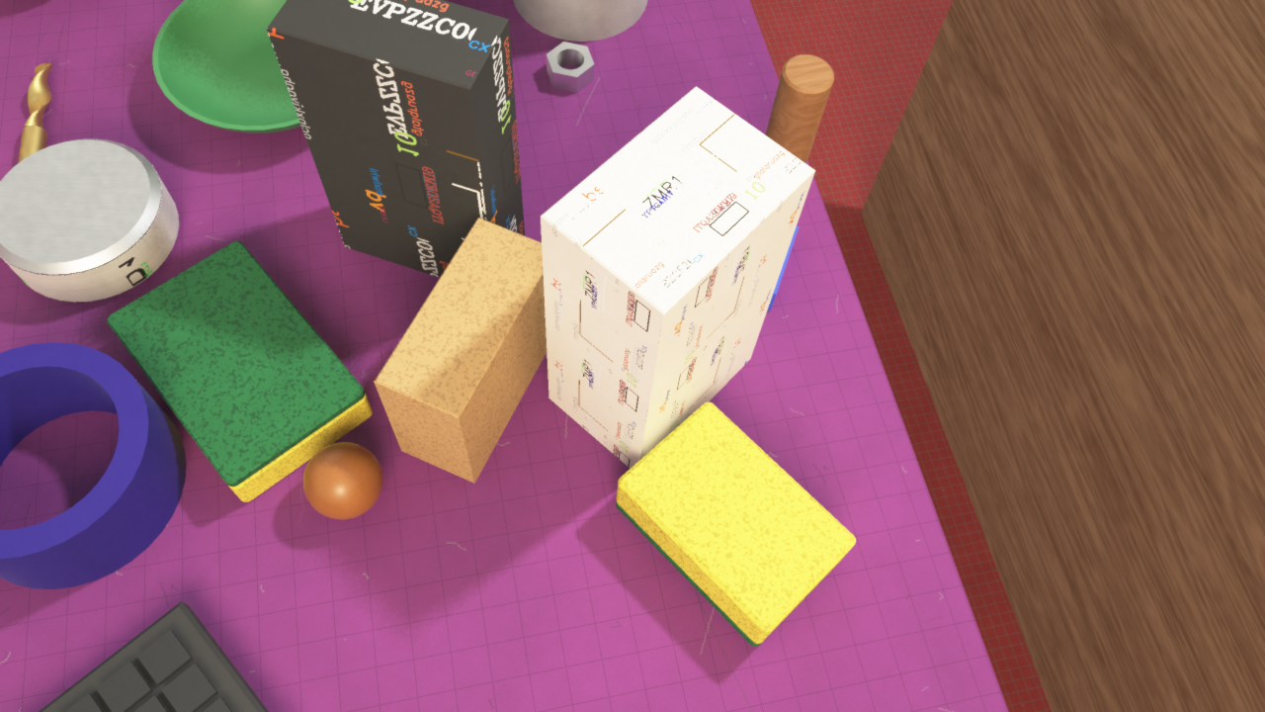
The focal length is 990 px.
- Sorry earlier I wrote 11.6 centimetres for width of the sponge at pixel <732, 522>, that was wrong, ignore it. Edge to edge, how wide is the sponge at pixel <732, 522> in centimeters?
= 6.6
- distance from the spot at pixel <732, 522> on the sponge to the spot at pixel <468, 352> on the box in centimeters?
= 13.9
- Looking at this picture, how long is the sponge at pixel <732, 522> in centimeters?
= 9.3
